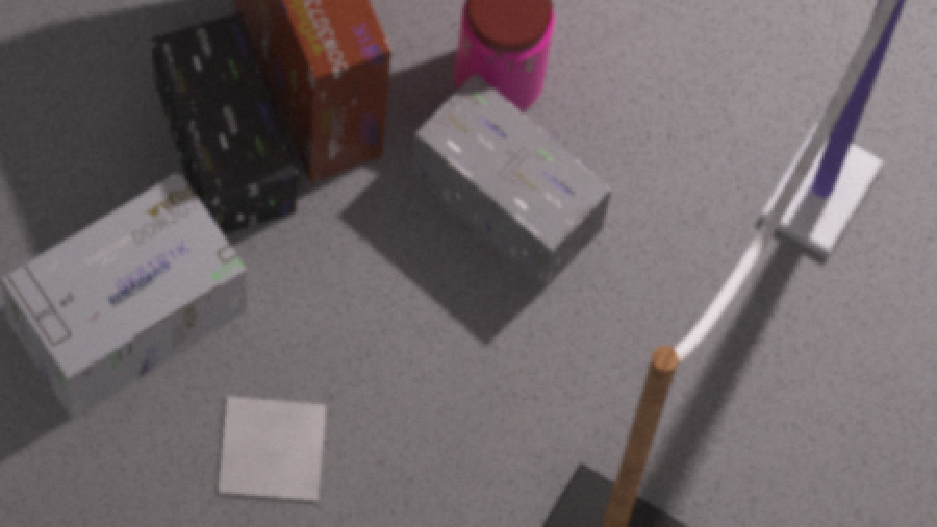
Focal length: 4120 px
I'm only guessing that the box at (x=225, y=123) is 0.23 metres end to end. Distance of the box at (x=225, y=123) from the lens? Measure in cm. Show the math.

True span: about 14.2 cm
Edge pixels: (192, 26), (257, 222)
Span in pixels = sqrt((257 - 192)^2 + (222 - 26)^2) = 206 px
Depth = focal length * true span / span in pixels = 4120 * 14.2 / 206 = 284.0 cm
